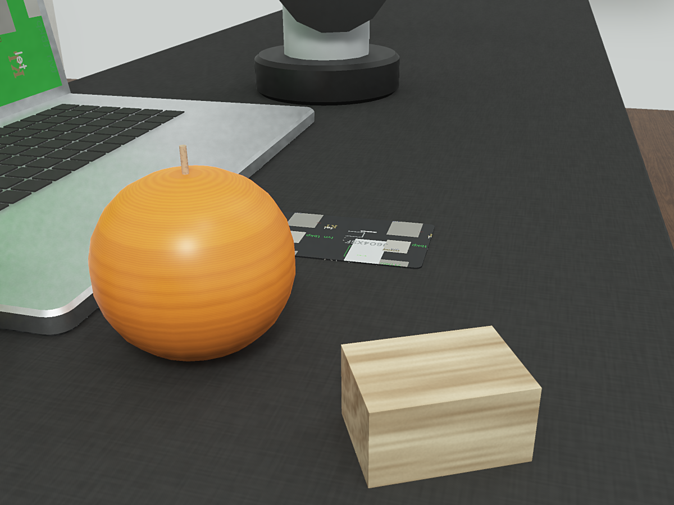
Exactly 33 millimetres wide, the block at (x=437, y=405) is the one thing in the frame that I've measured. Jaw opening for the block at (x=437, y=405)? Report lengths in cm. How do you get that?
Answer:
Real span ≈ 3.3 cm (given)
No estimate is needed, so the answer is 3.3 cm.
